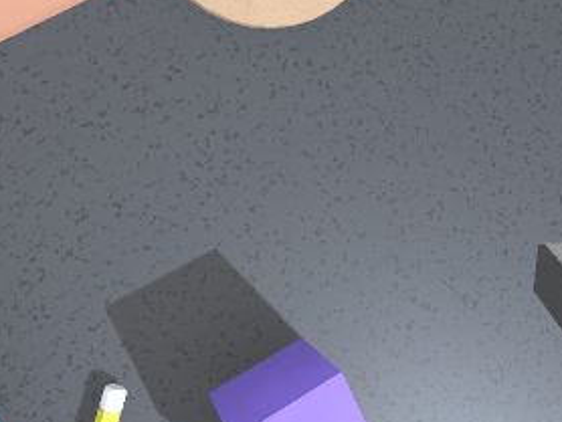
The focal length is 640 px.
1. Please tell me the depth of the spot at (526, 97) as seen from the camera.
29.2 cm
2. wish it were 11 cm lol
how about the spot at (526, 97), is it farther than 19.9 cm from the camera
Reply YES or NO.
YES
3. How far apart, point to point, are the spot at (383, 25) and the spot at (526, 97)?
7.9 cm
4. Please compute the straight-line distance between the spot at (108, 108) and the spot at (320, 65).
8.8 cm
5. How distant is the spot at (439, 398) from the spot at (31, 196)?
19.2 cm
